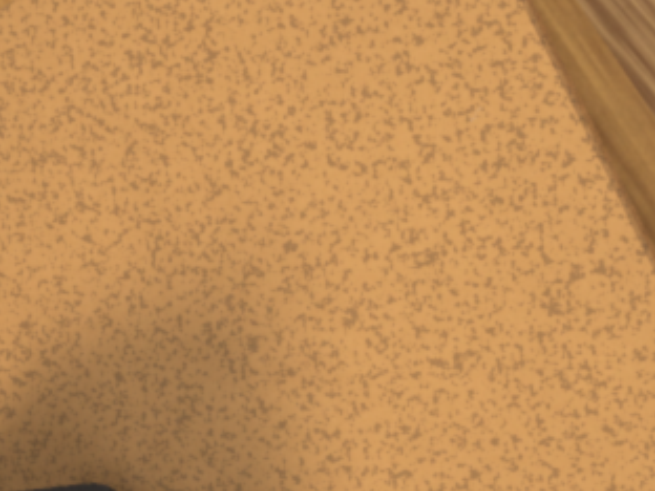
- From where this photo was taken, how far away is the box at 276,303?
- 15.8 centimeters
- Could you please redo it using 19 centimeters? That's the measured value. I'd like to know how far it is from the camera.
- 19 centimeters
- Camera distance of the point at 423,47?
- 17.3 centimeters
